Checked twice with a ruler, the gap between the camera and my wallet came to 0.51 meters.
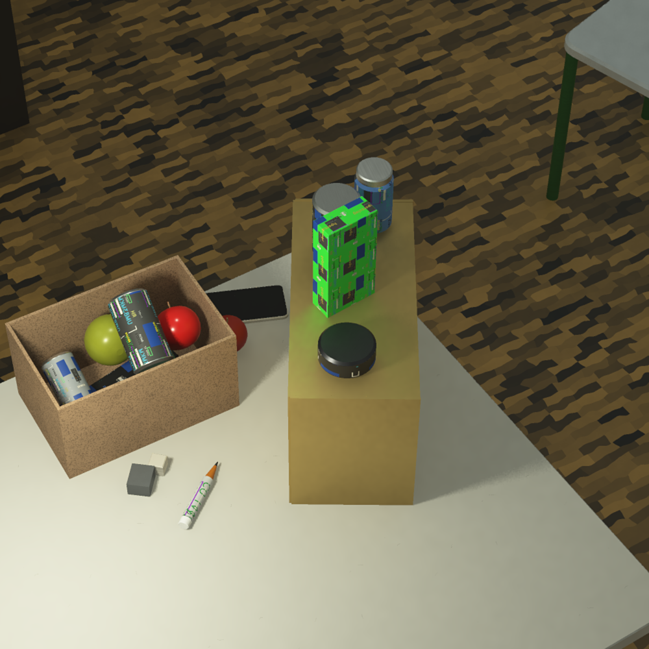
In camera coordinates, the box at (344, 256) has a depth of 2.6 meters.
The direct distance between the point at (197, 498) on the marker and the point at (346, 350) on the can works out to 0.4 meters.
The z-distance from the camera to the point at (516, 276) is 3.9 meters.
